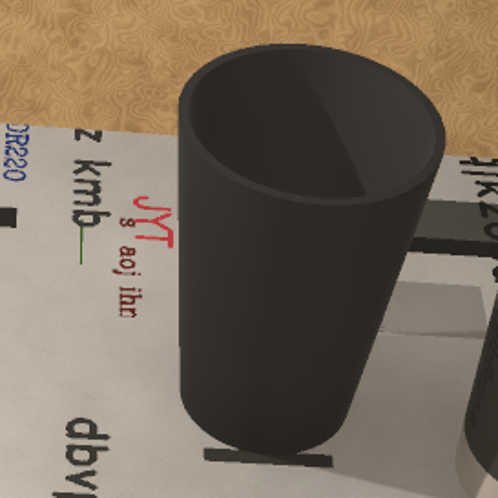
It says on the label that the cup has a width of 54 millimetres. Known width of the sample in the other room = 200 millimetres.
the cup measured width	54 millimetres
